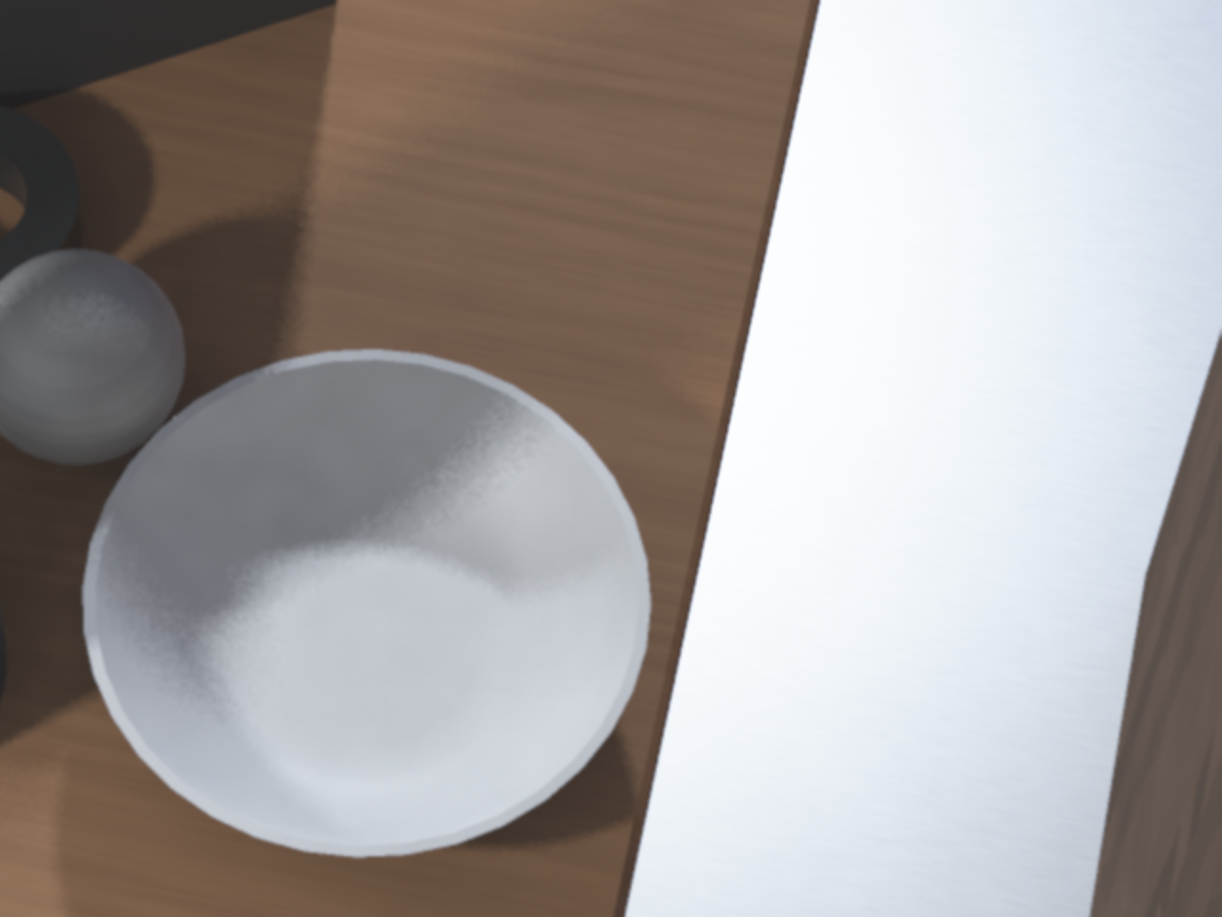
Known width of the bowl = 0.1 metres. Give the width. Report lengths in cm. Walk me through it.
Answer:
Physical size = 10.0 cm (from the question)
Answer: 10.0 cm
